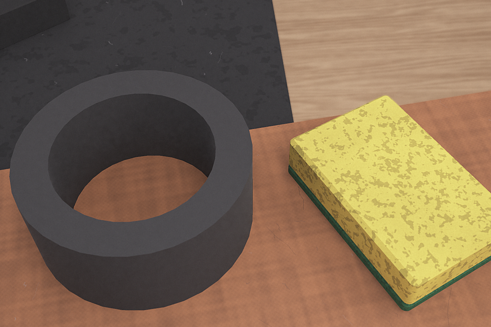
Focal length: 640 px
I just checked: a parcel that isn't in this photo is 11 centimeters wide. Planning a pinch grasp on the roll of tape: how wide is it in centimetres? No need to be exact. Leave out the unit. 11
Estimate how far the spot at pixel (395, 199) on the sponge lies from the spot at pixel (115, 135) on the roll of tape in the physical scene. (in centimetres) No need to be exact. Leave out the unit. 15
